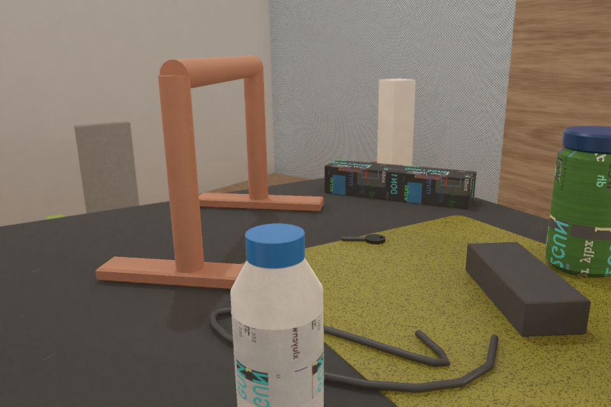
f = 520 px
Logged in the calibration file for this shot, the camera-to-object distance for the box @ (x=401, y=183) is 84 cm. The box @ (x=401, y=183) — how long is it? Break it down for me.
Depth ≈ 84.0 cm (your figure)
Endpoints: (325, 177), (474, 190)
Span in the image = √((474 - 325)² + (190 - 177)²) = 150 px
Actual span = depth × span in the image / focal length = 84.0 × 150 / 520 = 24.2 cm
